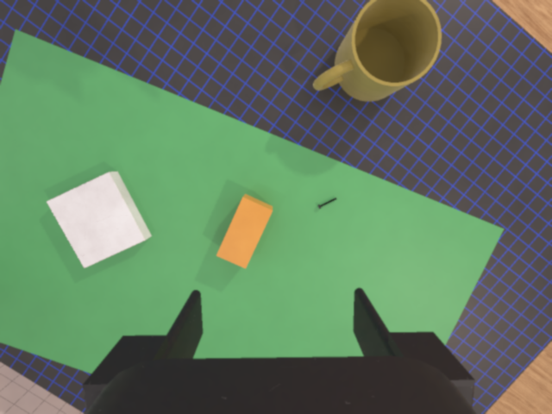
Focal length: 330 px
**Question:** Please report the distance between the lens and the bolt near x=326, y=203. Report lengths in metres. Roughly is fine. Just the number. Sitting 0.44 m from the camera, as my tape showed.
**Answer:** 0.44

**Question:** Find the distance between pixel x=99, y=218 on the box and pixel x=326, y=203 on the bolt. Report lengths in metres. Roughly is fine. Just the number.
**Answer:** 0.3

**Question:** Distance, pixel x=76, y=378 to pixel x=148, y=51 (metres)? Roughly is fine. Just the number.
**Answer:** 0.47

